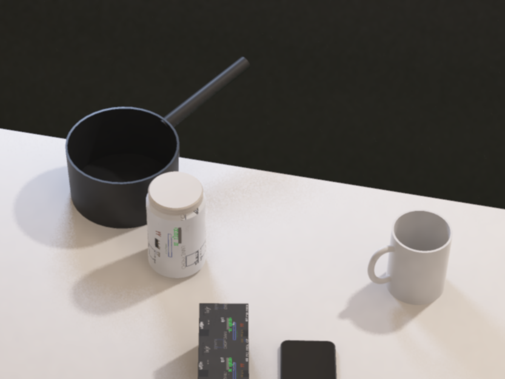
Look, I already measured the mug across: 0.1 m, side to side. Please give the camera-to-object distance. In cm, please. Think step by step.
Actual size ≈ 10.0 cm (your figure)
Edge pixels: (390, 239), (446, 274)
Size in the image = sqrt((446 - 390)^2 + (274 - 239)^2) = 66 px
Focal length ≈ 1590 px
Distance = focal length * actual size / size in the image = 1590 * 10.0 / 66 = 240.9 cm
